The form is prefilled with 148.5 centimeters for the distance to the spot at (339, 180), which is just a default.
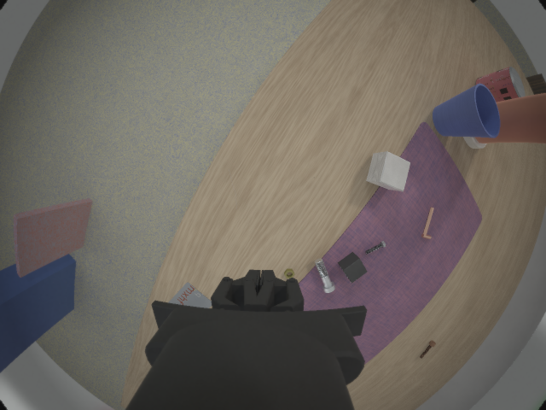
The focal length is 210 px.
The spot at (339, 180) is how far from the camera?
I'd say 27.2 centimeters.
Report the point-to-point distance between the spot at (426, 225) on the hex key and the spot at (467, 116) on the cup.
Around 18.5 centimeters.
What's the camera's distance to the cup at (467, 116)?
About 17.7 centimeters from the camera.
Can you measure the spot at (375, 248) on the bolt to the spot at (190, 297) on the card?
29.5 centimeters
